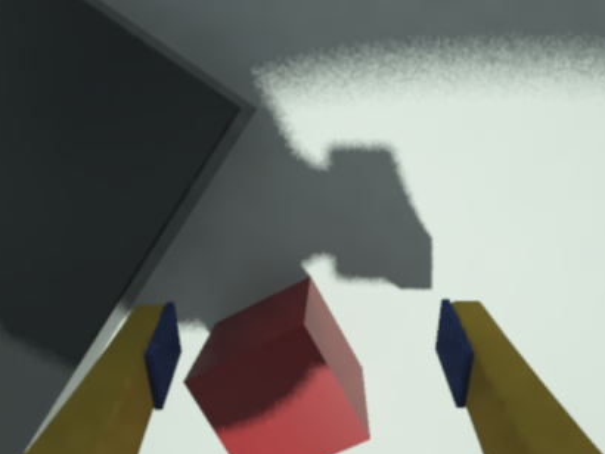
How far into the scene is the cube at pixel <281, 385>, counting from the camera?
About 11.2 cm.
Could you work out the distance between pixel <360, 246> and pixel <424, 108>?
About 4.1 cm.
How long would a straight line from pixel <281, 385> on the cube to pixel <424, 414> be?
About 5.7 cm.
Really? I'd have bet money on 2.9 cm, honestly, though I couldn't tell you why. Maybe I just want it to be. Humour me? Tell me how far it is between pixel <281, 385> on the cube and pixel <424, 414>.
About 5.7 cm.
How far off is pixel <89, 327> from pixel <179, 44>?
About 7.5 cm.
